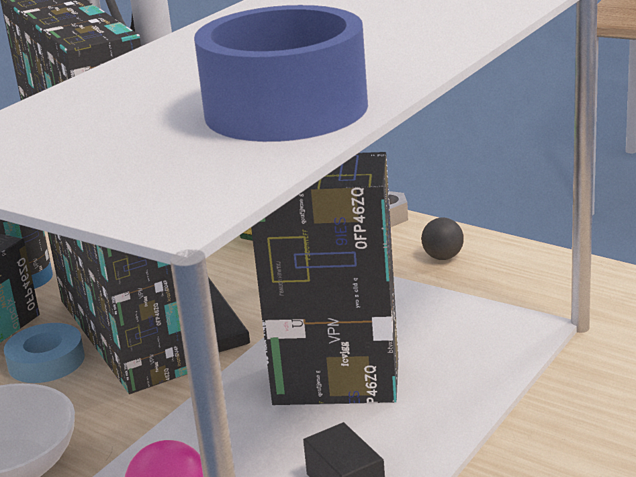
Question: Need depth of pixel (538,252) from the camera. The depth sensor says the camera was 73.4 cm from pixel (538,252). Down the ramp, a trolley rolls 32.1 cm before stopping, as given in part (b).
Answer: 73.4 cm

